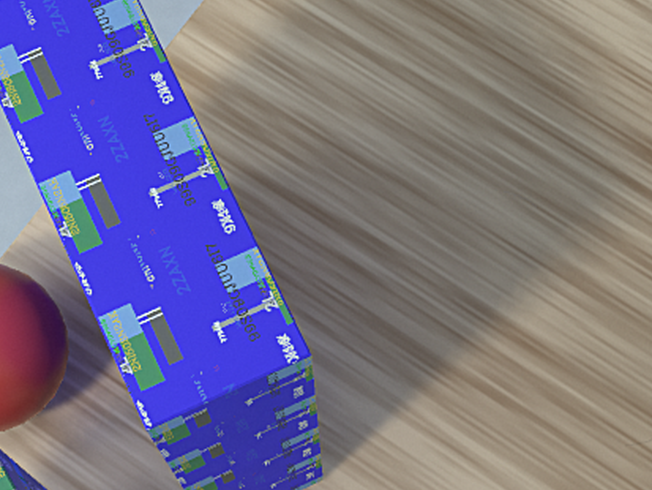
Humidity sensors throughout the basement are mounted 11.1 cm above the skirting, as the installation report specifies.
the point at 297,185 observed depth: 74.3 cm
